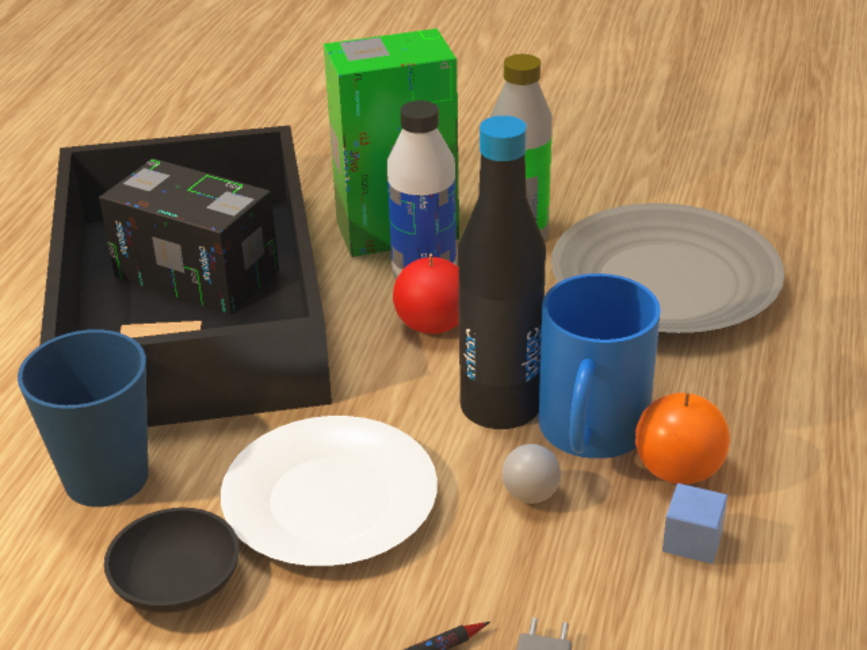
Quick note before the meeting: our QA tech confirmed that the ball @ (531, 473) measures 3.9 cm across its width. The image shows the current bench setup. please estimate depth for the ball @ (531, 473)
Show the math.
Real size ≈ 3.9 cm (given)
Endpoints: (501, 473), (560, 473)
Apparent size = 560 − 501 = 59 px
Focal length ≈ 1380 px
Distance = focal length × real size / apparent size = 1380 × 3.9 / 59 = 91.2 cm
